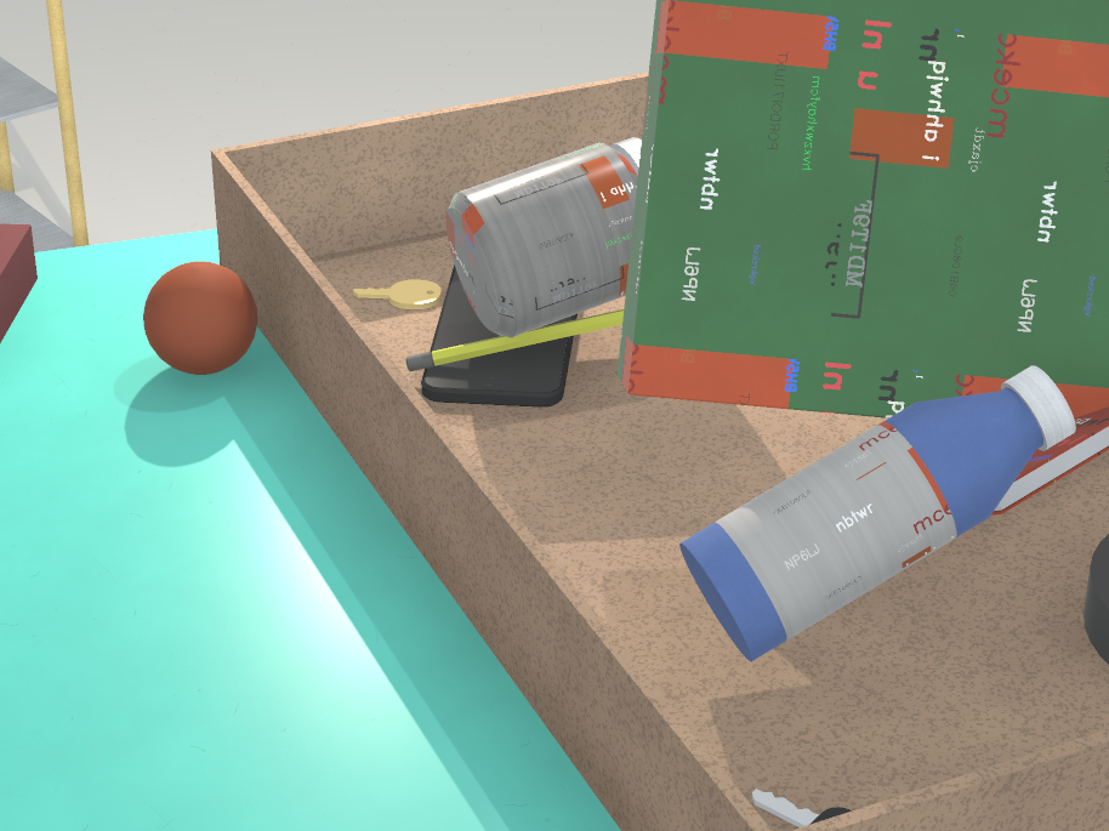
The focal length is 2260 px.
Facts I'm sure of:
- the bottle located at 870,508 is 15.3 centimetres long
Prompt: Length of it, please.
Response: 15.3 centimetres.

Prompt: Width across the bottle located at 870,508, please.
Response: Around 5 centimetres.

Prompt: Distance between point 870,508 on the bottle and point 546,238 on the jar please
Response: Around 31.3 centimetres.

